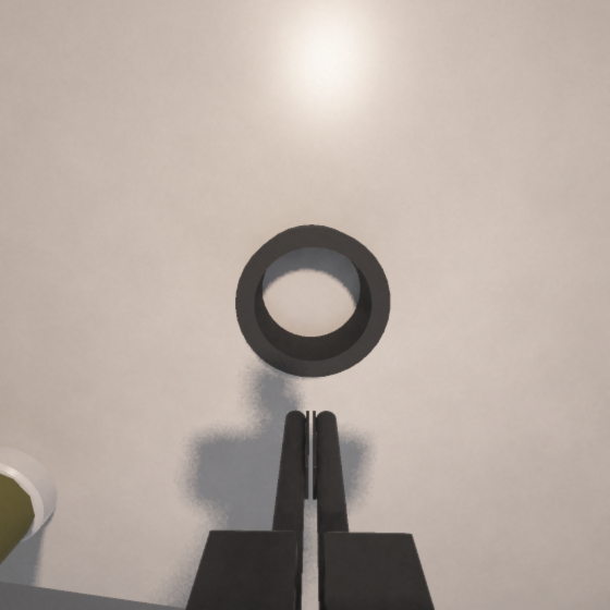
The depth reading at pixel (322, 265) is 26.7 centimeters.
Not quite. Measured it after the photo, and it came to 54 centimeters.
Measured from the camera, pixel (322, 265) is 54 centimeters away.
